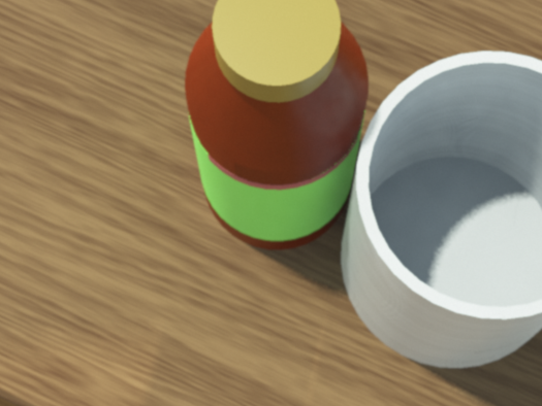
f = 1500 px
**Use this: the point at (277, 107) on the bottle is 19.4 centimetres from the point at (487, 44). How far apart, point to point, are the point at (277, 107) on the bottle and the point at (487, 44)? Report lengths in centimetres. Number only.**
19.4

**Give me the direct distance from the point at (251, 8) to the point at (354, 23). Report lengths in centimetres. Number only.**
19.4

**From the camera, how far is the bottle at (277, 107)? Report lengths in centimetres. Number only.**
45.5

